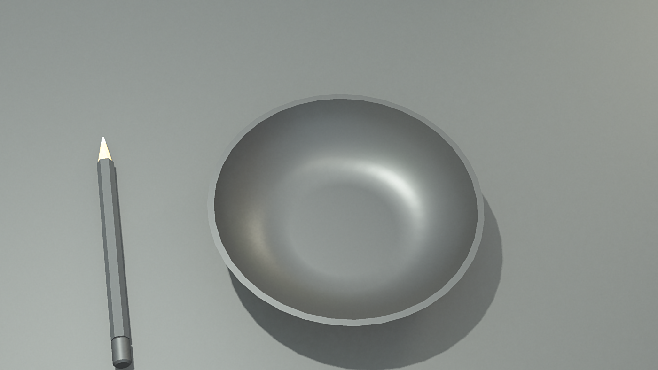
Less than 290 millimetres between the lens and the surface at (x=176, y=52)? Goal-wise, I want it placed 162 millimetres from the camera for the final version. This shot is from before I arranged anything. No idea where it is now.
no
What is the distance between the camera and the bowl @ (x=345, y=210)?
503 millimetres
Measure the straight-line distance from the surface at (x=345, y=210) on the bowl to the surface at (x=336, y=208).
5 millimetres
